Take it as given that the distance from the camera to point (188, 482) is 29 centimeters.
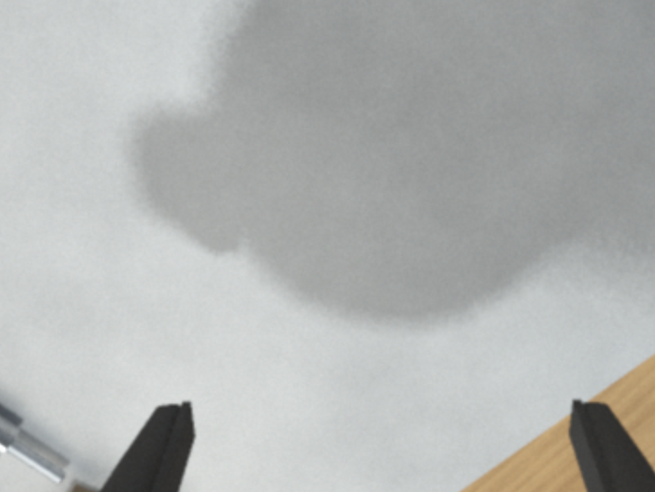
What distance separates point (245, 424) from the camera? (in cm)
28
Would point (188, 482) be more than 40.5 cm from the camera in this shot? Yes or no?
No
